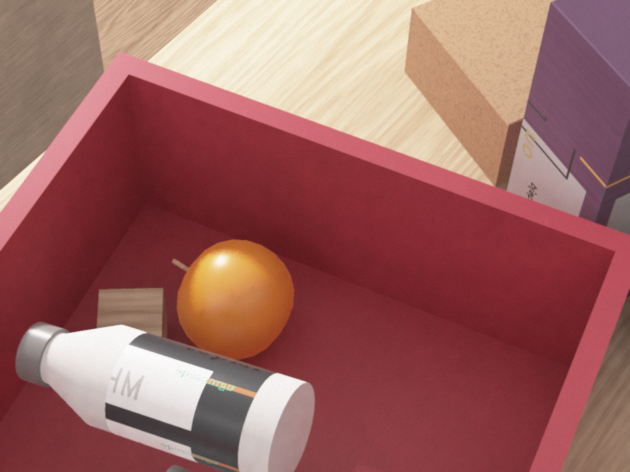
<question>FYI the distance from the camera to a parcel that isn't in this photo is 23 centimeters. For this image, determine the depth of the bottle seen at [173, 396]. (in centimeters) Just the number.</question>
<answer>60.8</answer>
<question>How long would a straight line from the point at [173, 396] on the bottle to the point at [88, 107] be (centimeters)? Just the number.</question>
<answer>18.1</answer>
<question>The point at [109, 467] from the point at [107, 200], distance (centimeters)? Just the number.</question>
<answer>15.2</answer>
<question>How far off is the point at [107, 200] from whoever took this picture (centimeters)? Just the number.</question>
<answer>75.7</answer>
